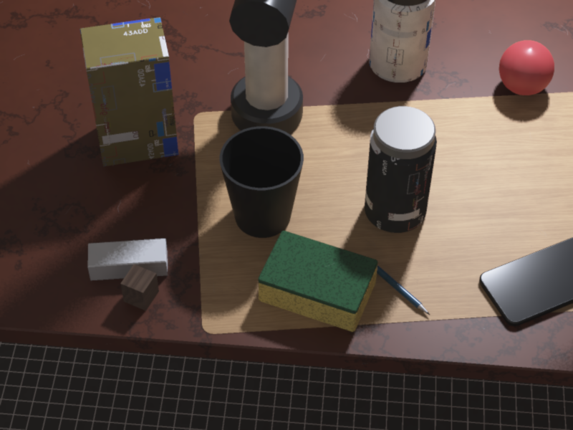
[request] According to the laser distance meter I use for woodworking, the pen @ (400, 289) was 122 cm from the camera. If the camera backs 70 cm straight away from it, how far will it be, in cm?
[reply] 192 cm
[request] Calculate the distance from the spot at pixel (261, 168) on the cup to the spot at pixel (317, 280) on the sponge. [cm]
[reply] 15 cm
